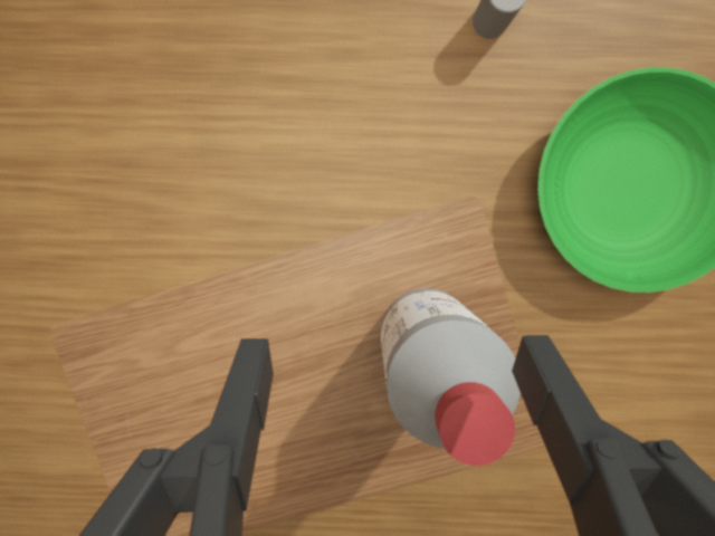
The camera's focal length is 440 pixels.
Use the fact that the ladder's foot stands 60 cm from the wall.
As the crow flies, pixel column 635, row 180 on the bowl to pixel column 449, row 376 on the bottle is 22.5 cm.
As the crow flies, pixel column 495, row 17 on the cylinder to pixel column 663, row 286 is 20.7 cm.
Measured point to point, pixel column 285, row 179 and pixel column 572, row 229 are 20.9 cm apart.
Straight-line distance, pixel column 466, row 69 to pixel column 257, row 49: 14.9 cm.
